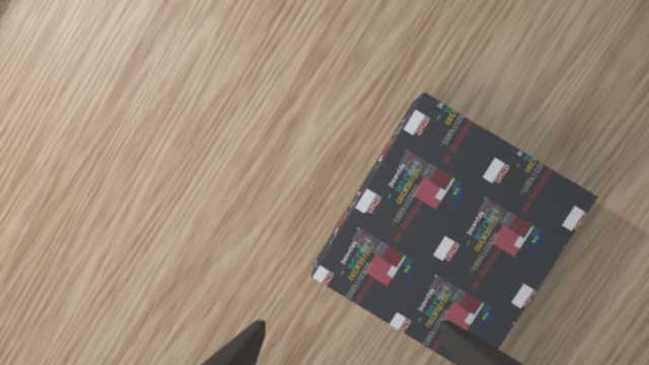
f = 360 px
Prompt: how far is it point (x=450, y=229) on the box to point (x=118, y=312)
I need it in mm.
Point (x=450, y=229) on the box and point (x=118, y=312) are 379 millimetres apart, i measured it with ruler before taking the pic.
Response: Straight line: 379 mm.

